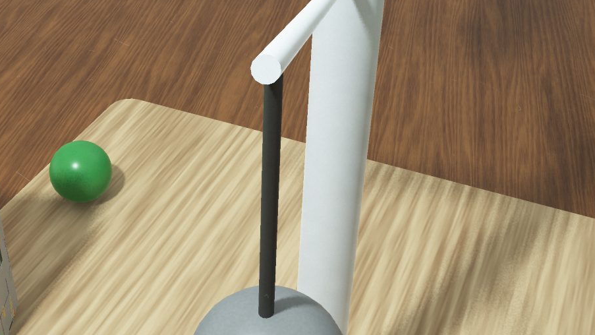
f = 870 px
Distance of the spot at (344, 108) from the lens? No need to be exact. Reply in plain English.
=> It's 33 cm away.
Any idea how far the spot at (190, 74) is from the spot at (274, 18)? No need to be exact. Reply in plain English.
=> It comes to 13 cm.
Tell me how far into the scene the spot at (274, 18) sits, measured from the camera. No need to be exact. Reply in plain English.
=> About 87 cm from the camera.
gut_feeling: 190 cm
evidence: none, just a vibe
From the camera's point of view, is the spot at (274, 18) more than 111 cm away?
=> Nope.
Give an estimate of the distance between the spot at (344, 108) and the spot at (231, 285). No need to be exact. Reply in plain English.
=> The distance is about 26 cm.
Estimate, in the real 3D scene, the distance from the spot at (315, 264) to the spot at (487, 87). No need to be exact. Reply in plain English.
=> approx 44 cm
